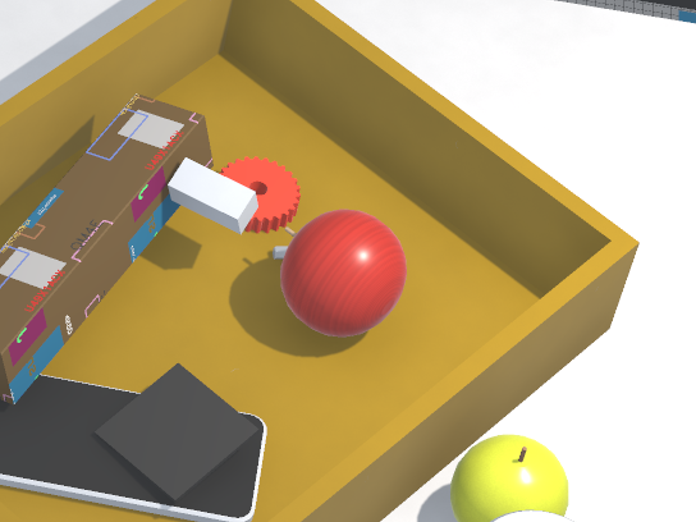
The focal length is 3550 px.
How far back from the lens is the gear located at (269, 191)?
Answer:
2.01 m
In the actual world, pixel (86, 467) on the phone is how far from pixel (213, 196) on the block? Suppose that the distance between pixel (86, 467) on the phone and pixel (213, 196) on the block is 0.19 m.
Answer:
0.19 m
